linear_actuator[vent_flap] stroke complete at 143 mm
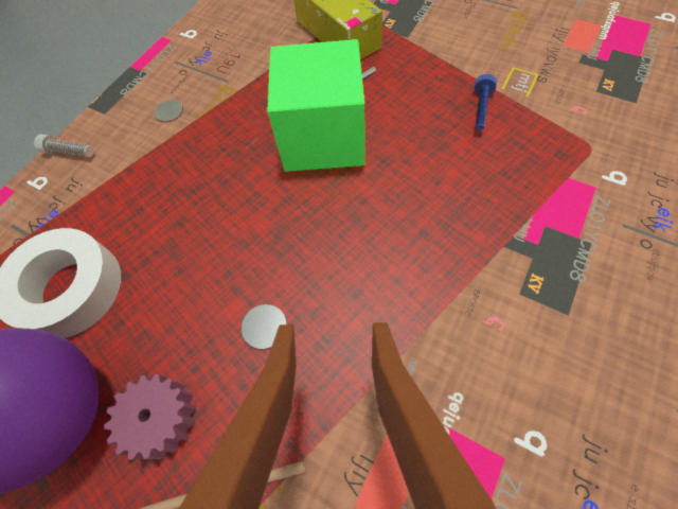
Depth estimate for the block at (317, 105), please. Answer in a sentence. Along the camera's viewing axis, the block at (317, 105) is 218 mm out.
